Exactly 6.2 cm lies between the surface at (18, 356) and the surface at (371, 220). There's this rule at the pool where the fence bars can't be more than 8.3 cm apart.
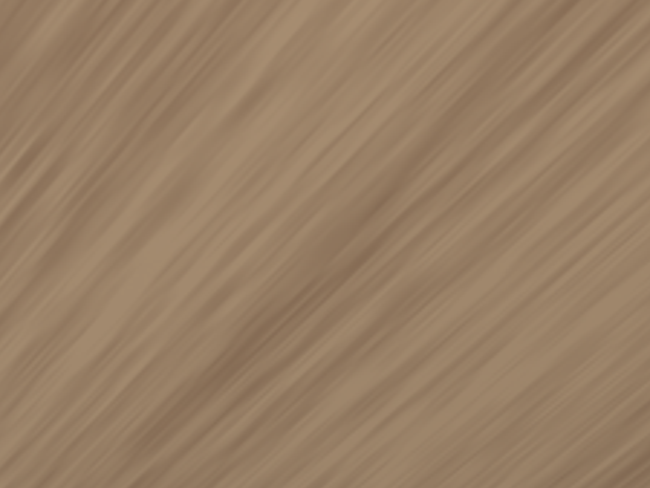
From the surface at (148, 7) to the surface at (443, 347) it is 7 cm.
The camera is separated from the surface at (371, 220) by 18.3 cm.
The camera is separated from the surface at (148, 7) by 16.7 cm.
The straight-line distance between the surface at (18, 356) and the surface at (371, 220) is 6.2 cm.
